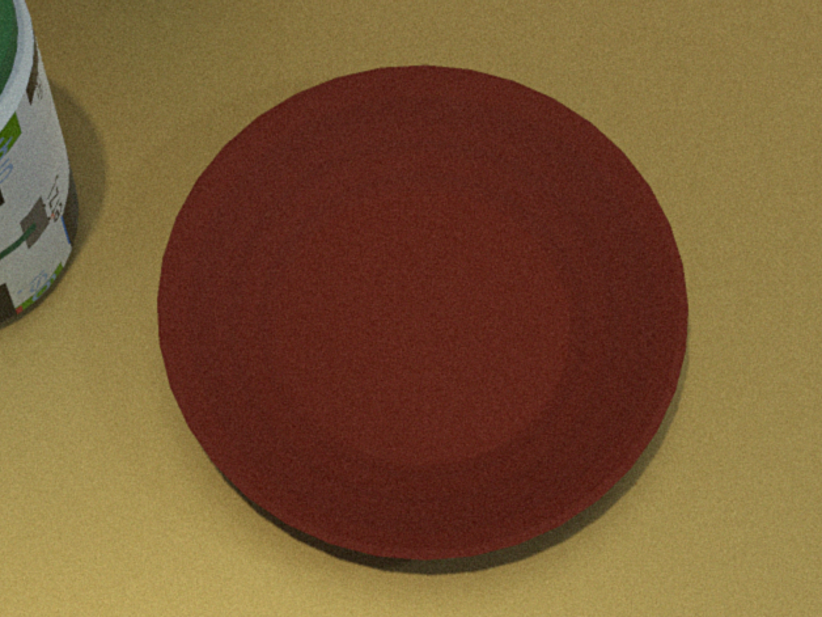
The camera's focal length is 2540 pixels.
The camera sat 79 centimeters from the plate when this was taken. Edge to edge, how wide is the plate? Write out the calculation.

Depth = 79.0 cm (given)
Edge pixels: (157, 313), (687, 313)
Size in pixels = 687 - 157 = 530 px
True size = depth * size in pixels / focal length = 79.0 * 530 / 2540 = 16.5 cm
